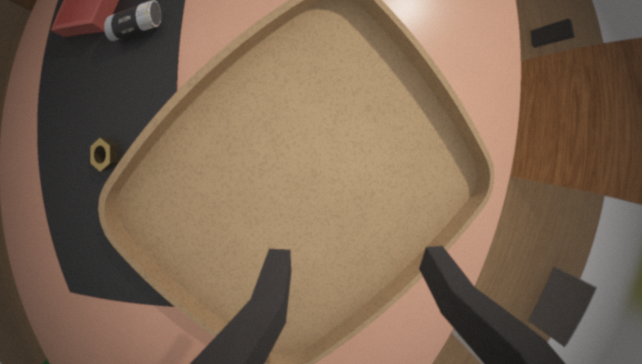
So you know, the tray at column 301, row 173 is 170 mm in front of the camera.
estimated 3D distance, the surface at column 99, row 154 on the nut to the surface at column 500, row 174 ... 373 mm
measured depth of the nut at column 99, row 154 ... 136 mm
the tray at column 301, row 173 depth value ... 170 mm
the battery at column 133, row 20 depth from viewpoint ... 113 mm
